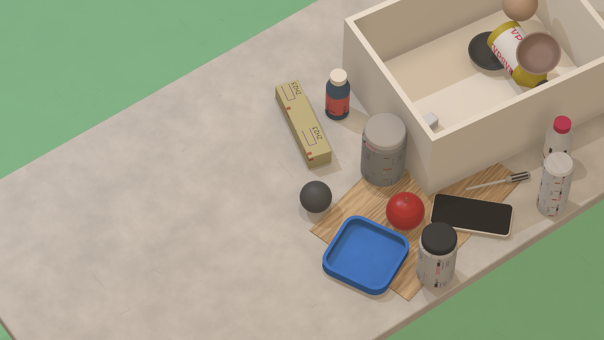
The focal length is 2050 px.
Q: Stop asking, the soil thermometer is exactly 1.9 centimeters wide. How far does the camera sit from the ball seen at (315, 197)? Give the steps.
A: True span ≈ 5.6 cm
Edges: (299, 197), (331, 197)
Apparent span = 331 − 299 = 32 px
Distance from the camera = focal length × true span / apparent span = 2050 × 5.6 / 32 = 358.8 cm
